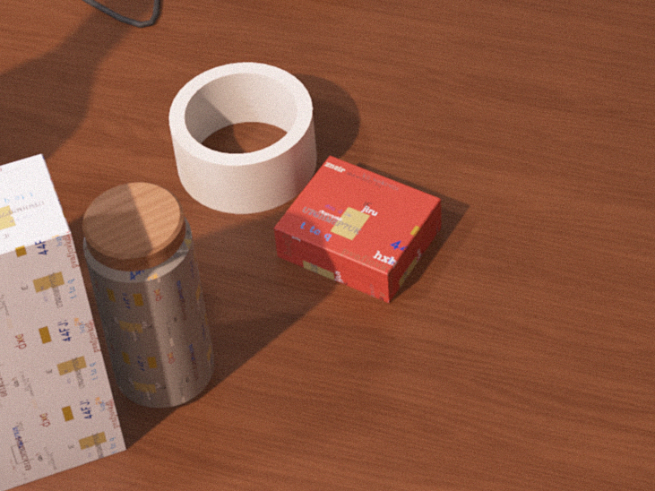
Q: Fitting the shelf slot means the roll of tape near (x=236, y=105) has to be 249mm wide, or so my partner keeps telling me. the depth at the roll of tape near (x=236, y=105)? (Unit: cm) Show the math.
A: Physical size ~ 9.3 cm
Edges: (174, 146), (314, 129)
Size in the image = sqrt((314 - 174)**2 + (146 - 129)**2) = 141 px
Focal length ~ 1840 px
Depth = focal length * physical size / size in the image = 1840 * 9.3 / 141 = 121.4 cm
